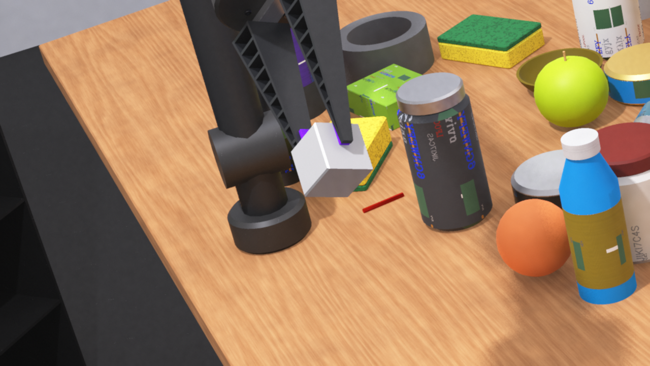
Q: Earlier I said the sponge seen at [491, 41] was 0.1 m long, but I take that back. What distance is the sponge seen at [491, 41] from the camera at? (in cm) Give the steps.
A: Real span ≈ 11.6 cm
Edges: (440, 35), (540, 47)
Apparent span = sqrt((540 - 440)^2 + (47 - 35)^2) = 101 px
Focal length ≈ 1680 px
Depth = focal length * real span / apparent span = 1680 * 11.6 / 101 = 193.0 cm
